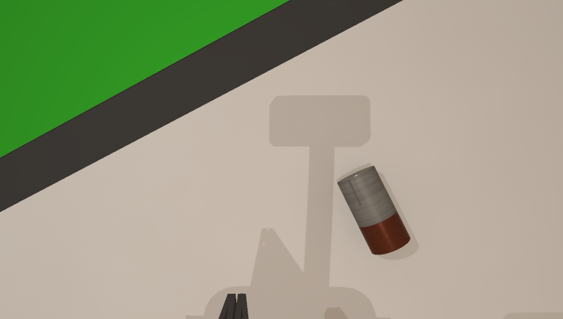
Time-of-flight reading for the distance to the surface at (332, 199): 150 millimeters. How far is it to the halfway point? 75 millimeters
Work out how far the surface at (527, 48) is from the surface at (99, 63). Approximately 996 millimeters
